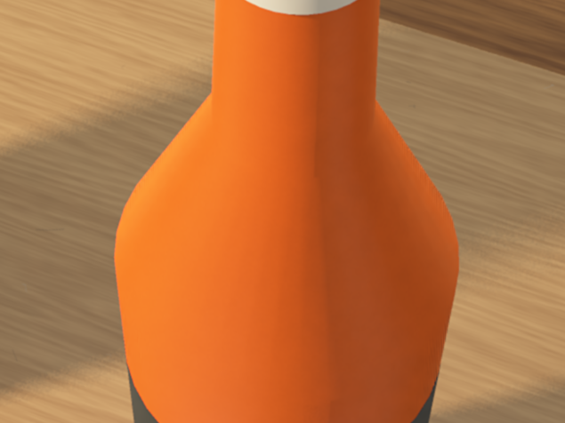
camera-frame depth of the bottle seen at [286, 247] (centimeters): 33
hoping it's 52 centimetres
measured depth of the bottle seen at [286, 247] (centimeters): 33
